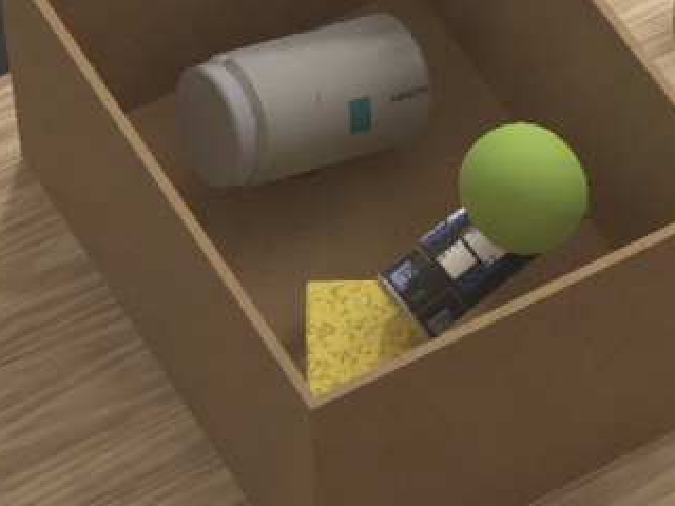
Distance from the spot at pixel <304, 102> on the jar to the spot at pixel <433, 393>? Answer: 0.9 ft.
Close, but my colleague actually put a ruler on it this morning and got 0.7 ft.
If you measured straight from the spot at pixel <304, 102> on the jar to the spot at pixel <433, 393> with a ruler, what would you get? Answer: 0.7 ft.
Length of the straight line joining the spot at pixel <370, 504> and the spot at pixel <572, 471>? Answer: 0.4 ft.
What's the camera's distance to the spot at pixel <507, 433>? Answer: 6 ft.
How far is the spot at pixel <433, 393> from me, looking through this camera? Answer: 5.8 ft.
